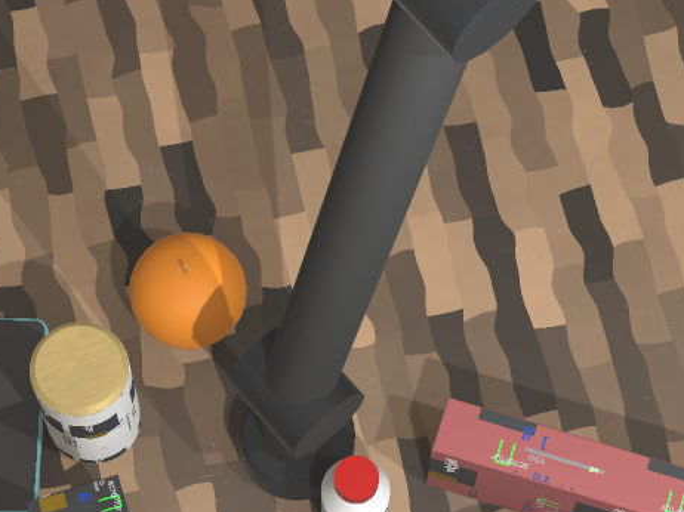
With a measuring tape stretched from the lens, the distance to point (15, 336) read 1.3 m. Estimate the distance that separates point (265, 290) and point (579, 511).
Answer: 0.22 m
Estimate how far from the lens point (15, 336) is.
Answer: 1.3 m
